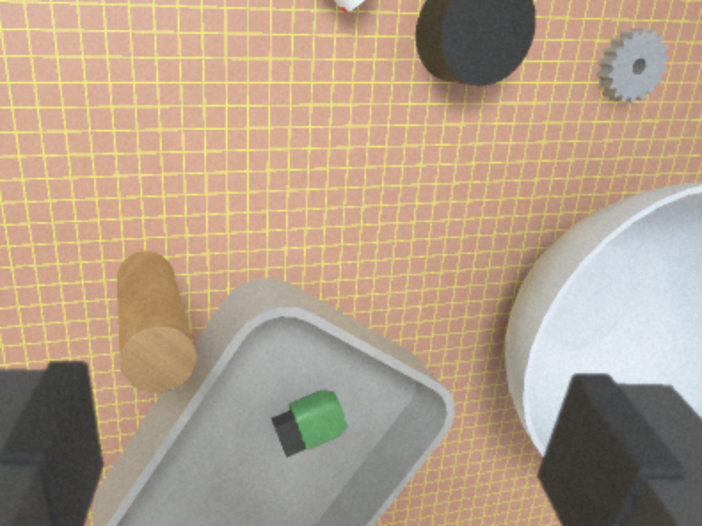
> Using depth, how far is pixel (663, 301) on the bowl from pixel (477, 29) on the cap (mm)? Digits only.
220
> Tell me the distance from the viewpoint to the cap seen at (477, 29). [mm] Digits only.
265
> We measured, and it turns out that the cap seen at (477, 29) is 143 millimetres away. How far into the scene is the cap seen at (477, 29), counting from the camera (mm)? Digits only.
143
